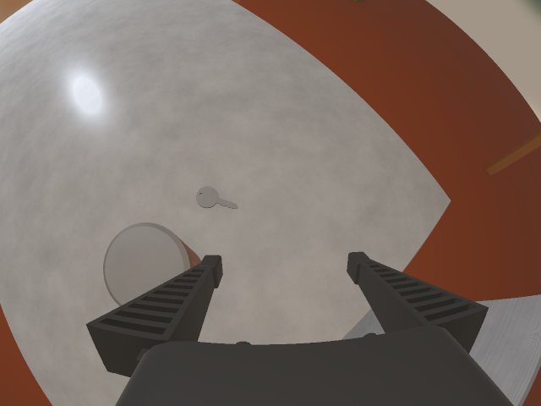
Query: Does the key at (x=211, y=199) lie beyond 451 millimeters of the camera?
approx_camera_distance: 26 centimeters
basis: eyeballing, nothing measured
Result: No.
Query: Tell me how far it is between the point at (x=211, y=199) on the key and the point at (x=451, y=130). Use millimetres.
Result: About 1791 millimeters.
